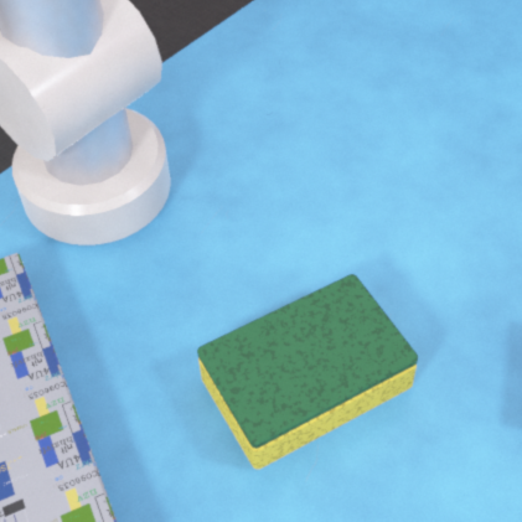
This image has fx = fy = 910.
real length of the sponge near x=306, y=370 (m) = 0.097
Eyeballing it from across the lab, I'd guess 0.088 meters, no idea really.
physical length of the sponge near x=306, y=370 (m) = 0.097
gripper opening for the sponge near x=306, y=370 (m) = 0.066
